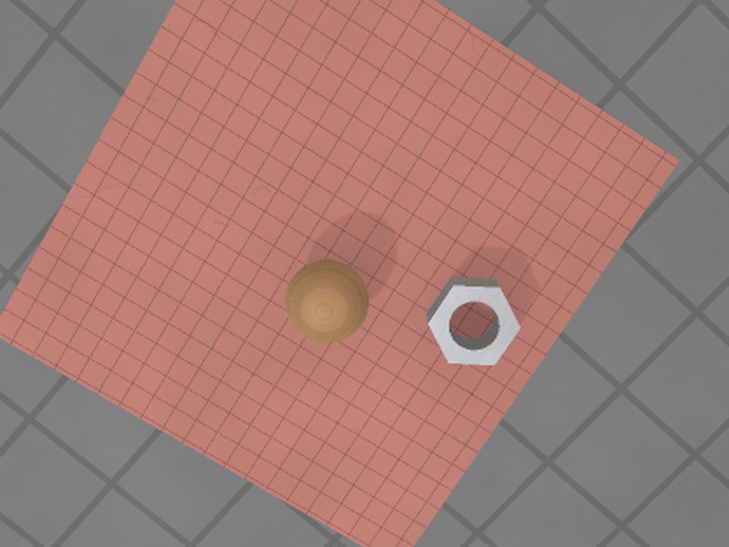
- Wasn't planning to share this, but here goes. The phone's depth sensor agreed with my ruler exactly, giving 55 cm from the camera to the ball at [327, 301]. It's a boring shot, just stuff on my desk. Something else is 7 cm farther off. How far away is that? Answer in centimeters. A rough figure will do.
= 62
